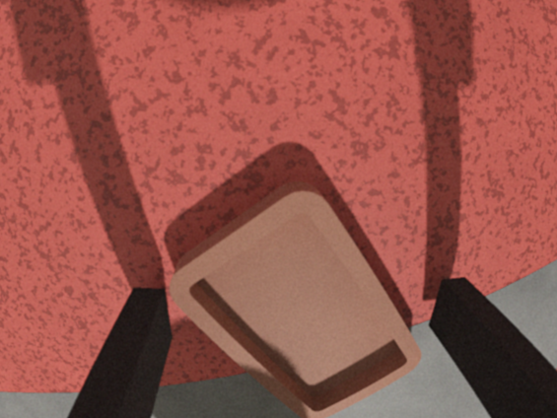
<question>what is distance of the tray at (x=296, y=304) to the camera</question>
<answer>0.126 meters</answer>
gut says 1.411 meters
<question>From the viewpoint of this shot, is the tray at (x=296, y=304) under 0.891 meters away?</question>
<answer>yes</answer>
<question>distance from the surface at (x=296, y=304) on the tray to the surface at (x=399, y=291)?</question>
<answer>0.044 meters</answer>
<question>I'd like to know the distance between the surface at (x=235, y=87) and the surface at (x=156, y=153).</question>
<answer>0.034 meters</answer>
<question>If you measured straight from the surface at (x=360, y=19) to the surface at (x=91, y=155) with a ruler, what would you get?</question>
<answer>0.103 meters</answer>
